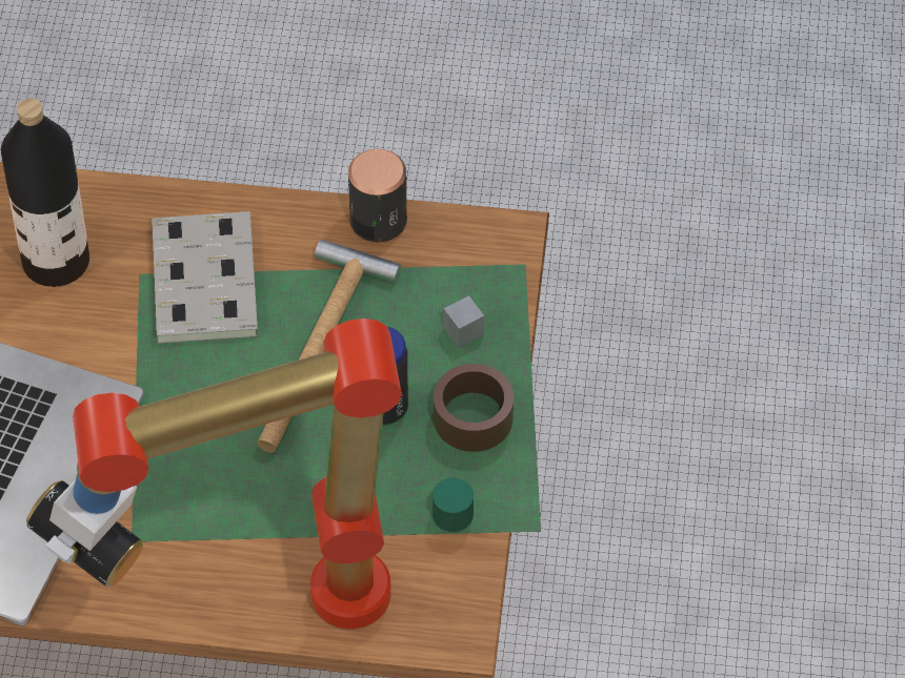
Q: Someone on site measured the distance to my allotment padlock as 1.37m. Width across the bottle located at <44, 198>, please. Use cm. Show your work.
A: Distance from the camera: about 384.1 cm
Edge pixels: (10, 197), (77, 187)
Size in the image = sqrt((77 - 10)^2 + (197 - 187)^2) = 68 px
Focal length: about 3100 px
Actual size = distance from the camera * size in the image / focal length = 384.1 * 68 / 3100 = 8.4 cm
